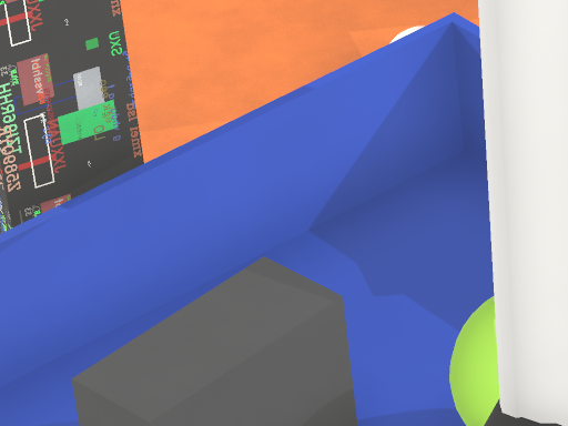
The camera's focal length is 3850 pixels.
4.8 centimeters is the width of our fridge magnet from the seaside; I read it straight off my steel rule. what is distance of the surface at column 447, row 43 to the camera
Approximately 180 centimeters
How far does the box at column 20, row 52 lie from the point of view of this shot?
Approximately 169 centimeters
